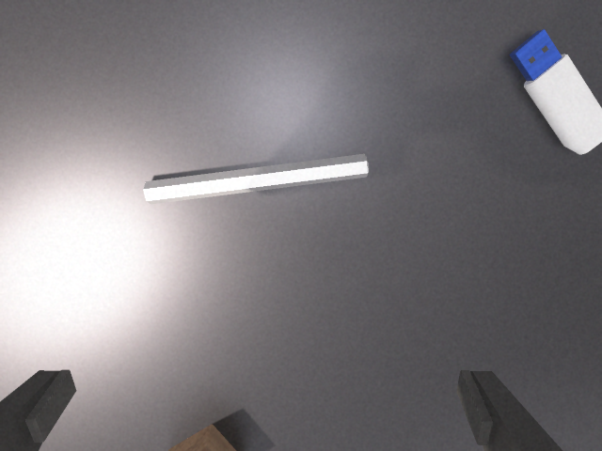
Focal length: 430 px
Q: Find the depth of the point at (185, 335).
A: Roughly 7.2 in.
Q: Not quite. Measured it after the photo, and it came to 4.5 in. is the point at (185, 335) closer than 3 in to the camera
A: No.
